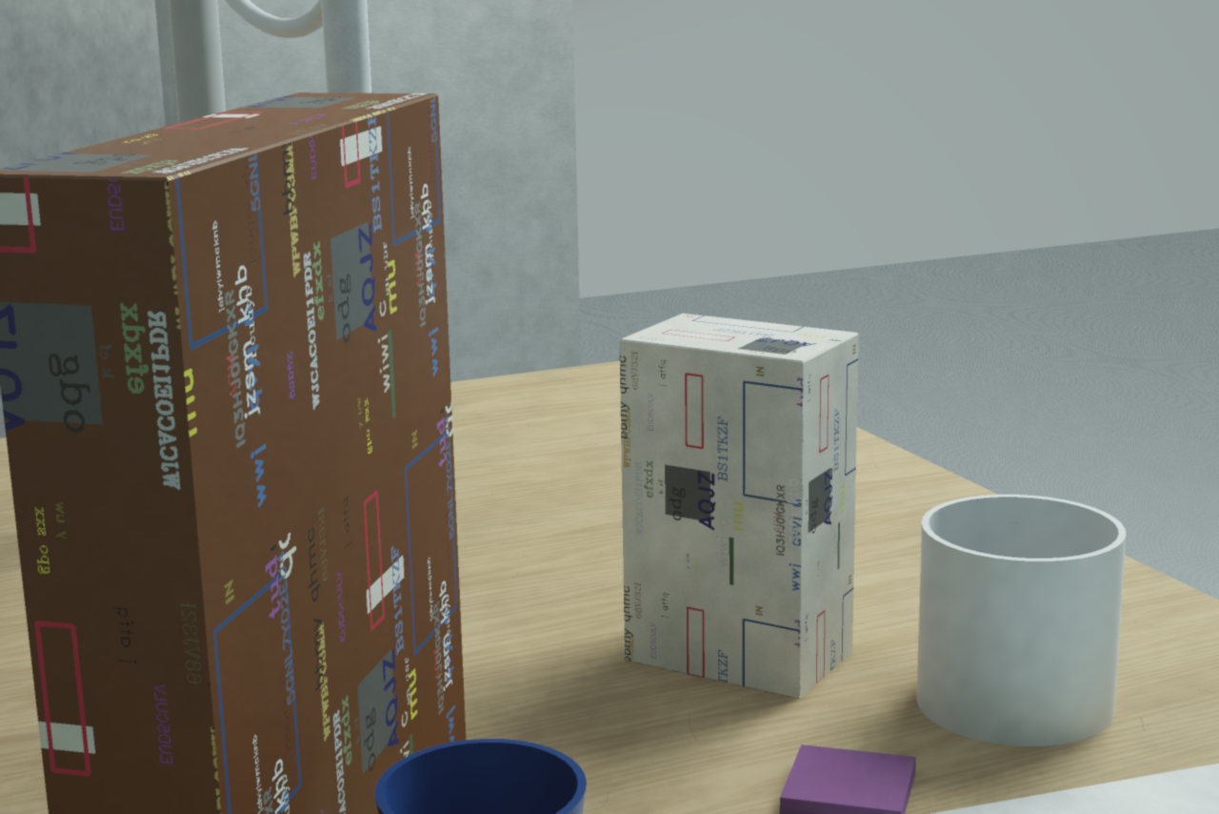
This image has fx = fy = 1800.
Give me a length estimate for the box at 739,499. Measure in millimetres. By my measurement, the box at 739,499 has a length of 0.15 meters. 150 mm.
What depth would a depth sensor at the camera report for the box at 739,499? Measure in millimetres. 723 mm.
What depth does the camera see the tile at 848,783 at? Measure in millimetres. 646 mm.
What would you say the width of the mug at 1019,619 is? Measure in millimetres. 76 mm.
